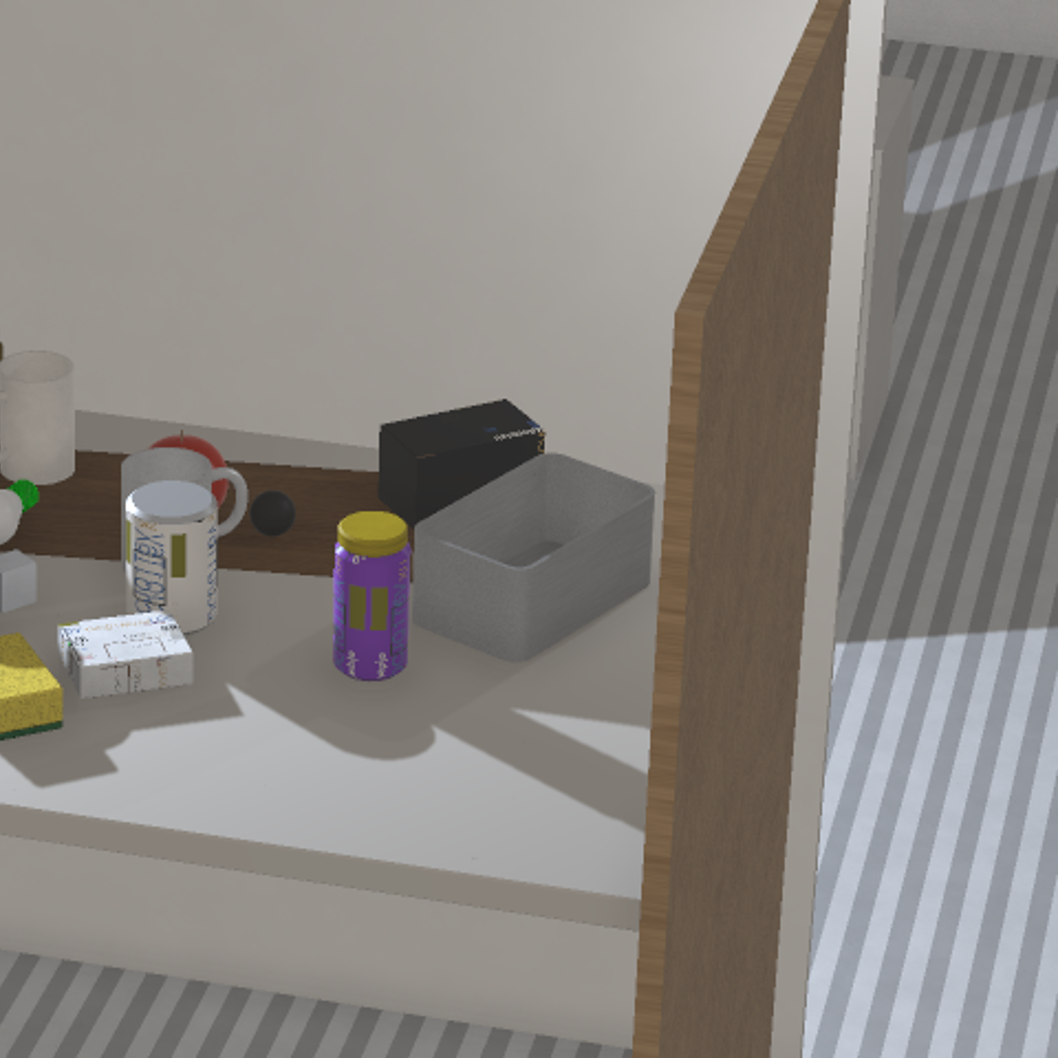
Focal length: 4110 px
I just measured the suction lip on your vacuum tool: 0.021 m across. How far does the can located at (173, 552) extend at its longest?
I'd say 0.11 m.

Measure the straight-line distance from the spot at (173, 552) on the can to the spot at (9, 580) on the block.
Straight line: 0.15 m.

